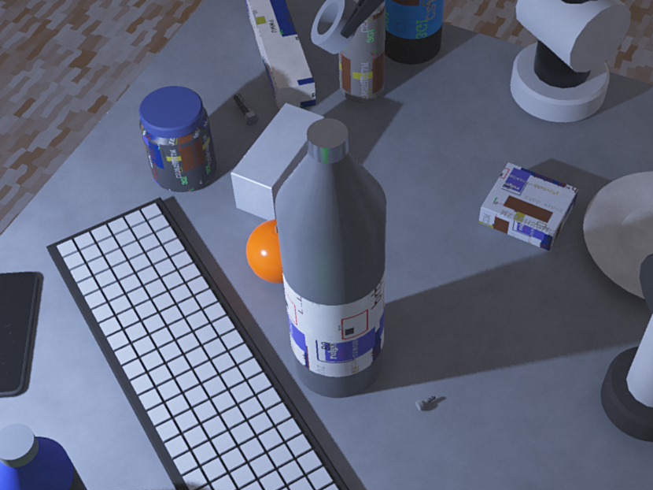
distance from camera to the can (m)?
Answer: 1.117m
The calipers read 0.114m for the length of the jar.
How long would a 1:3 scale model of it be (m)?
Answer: 0.038m
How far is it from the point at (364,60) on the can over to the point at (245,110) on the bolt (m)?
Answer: 0.151m
